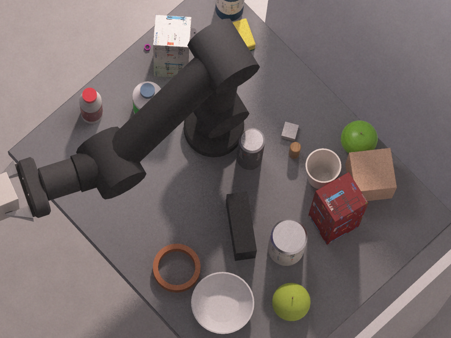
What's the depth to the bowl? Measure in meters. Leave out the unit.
3.73
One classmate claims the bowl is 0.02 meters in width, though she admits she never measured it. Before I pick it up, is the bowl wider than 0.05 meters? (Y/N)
Y
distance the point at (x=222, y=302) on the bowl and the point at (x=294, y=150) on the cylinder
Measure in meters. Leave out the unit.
0.35
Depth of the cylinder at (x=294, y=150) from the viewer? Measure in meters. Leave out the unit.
3.77
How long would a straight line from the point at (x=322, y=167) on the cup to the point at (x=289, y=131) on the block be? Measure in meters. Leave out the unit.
0.1
